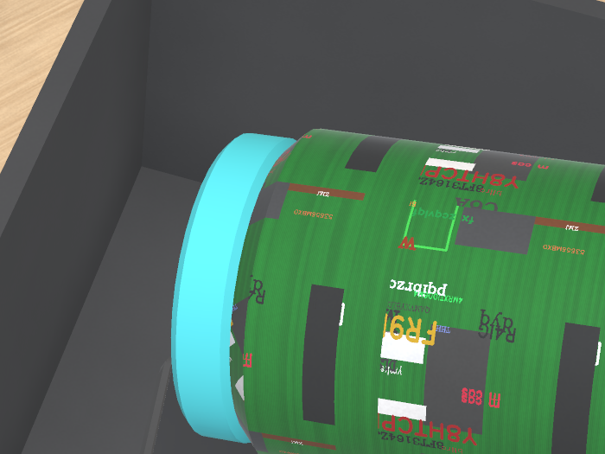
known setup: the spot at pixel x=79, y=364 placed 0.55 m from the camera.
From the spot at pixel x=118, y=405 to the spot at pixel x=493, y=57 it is 0.15 m.
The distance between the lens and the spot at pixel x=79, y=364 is 0.55 m.
